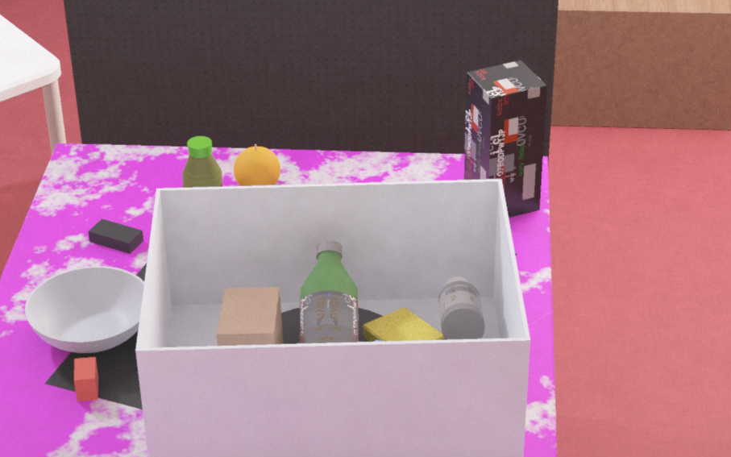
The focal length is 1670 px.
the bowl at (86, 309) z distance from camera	2.02m
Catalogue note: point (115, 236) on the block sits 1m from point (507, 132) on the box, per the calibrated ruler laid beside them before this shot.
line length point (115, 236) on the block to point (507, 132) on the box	1m
